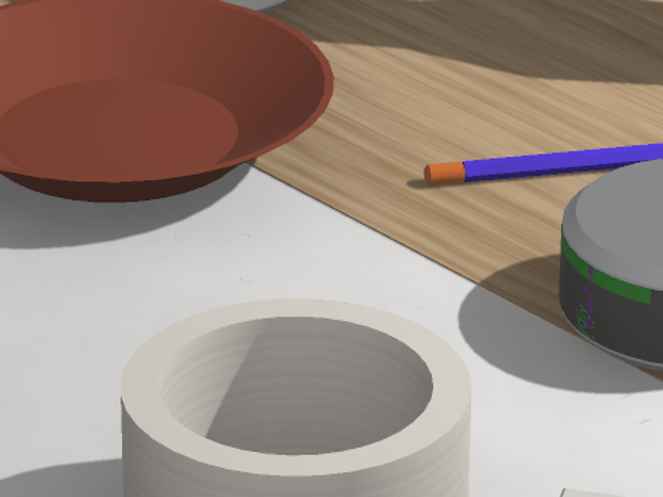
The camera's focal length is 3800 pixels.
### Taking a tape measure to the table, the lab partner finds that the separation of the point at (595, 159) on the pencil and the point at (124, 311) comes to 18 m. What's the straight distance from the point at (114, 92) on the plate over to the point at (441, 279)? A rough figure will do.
About 17 cm.

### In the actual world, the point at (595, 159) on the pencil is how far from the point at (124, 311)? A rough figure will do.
I think there's been a mix-up: it looks like 18 cm, not 18 m.

